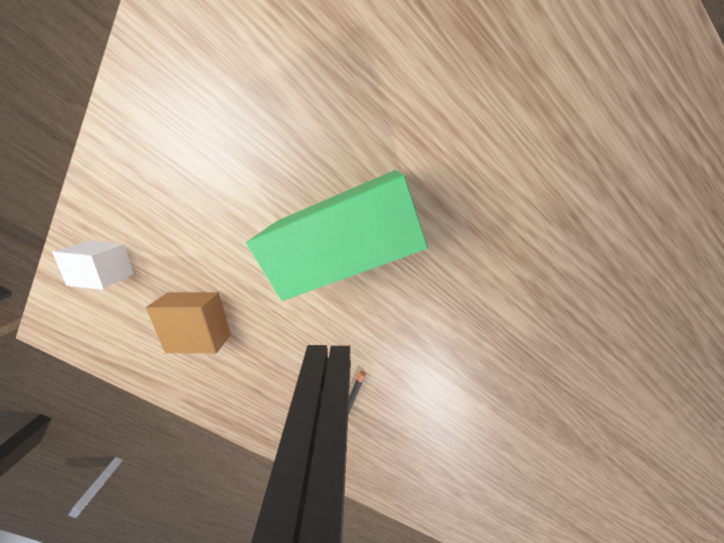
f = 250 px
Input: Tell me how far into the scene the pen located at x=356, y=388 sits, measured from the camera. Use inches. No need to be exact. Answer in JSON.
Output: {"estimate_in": 13}
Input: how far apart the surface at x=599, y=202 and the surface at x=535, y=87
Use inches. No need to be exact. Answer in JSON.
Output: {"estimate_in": 5}
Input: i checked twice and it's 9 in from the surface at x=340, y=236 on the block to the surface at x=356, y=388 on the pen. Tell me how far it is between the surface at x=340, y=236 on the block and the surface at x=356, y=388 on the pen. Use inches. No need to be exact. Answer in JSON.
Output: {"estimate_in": 9}
